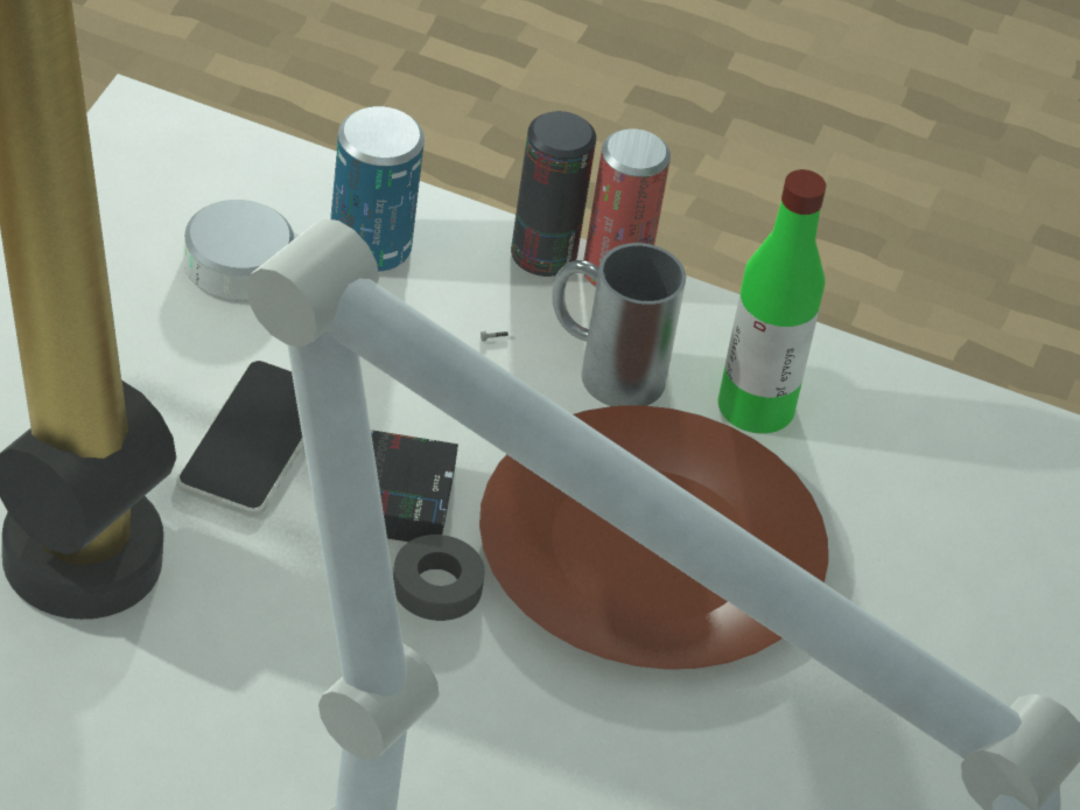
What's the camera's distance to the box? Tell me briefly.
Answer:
The box sits 257 cm from the camera.
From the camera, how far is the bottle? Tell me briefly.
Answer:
The range from the camera to the bottle is 259 cm.
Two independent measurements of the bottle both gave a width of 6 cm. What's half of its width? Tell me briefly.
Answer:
That comes to 3 cm.
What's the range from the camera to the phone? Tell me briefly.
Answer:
The distance from the camera to the phone is 264 cm.
